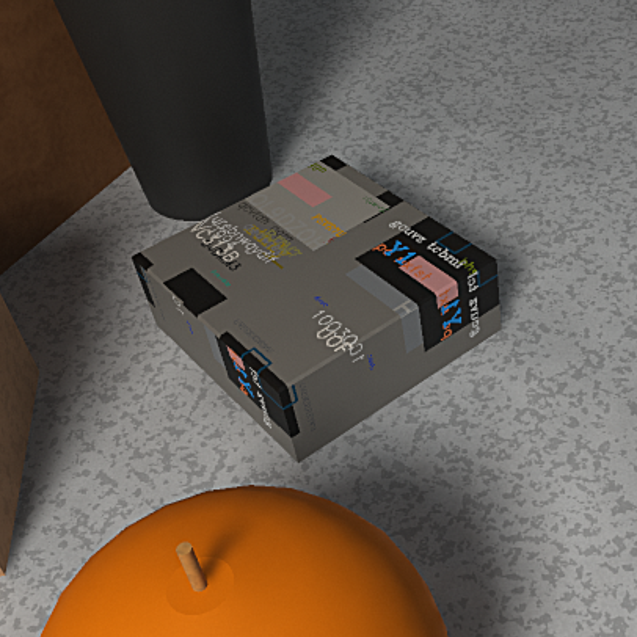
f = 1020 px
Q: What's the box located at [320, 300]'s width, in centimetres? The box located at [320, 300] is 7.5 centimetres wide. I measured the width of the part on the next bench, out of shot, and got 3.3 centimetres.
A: 7.5 centimetres
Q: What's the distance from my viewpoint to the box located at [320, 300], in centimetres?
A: 26.3 centimetres
